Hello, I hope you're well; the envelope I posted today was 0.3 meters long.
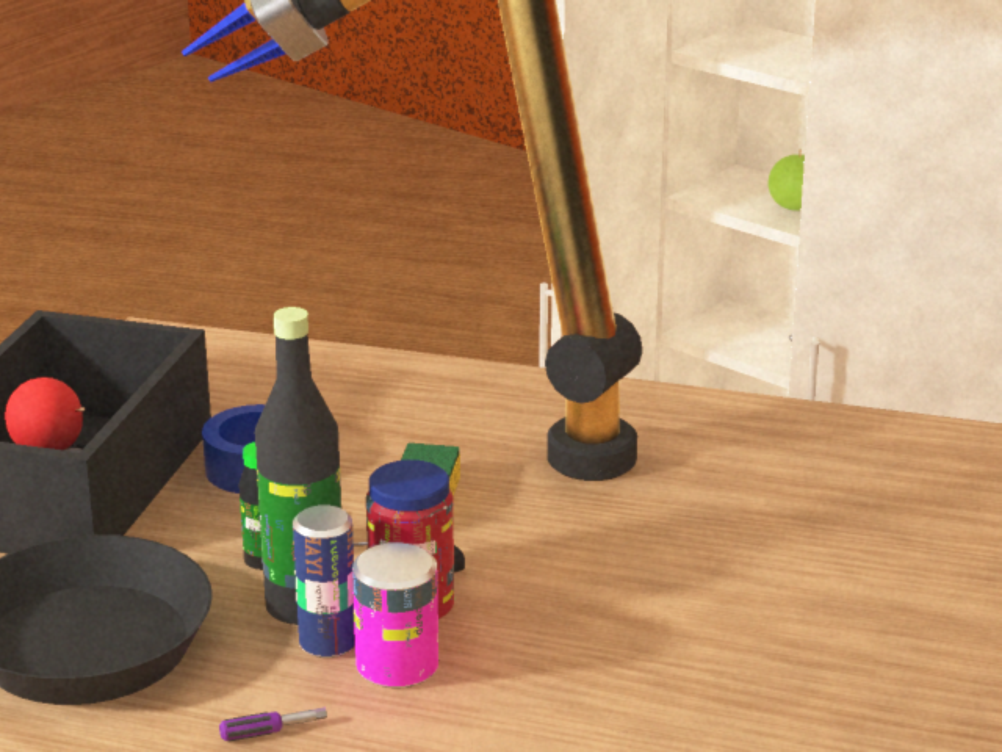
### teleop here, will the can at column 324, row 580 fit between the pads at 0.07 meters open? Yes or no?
yes

